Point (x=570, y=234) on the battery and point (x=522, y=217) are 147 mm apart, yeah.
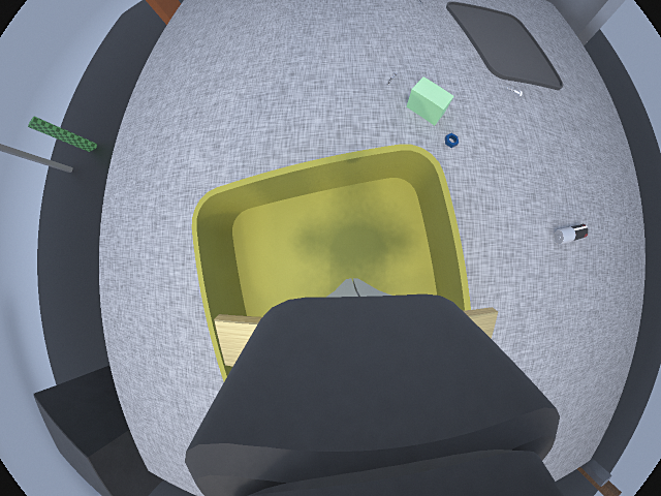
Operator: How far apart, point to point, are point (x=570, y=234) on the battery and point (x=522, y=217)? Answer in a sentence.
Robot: Going straight from point (x=570, y=234) on the battery to point (x=522, y=217) covers 147 mm.
